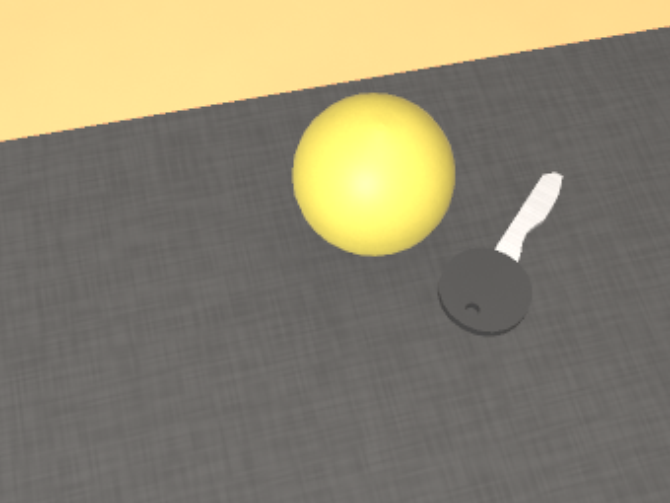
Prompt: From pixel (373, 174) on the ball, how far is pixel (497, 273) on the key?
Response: 2 inches

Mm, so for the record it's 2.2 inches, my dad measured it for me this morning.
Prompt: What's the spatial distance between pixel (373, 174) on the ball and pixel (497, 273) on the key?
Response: 2.2 inches

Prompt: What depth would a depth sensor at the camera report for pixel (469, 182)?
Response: 13.3 inches

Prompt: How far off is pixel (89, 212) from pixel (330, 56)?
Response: 3.7 inches

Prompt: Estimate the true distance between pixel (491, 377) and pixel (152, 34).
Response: 6.2 inches

